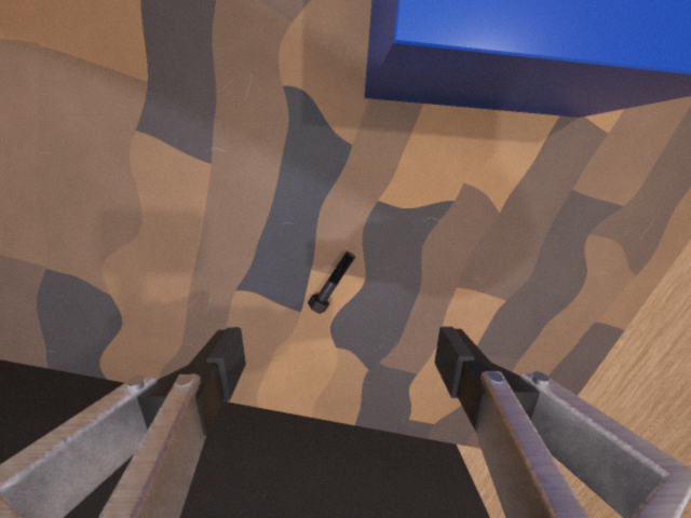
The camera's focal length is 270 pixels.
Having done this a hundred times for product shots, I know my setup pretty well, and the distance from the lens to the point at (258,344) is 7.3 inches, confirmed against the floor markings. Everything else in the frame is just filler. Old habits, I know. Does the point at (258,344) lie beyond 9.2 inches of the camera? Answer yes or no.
no
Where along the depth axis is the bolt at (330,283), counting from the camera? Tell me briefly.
That's 6.5 inches.
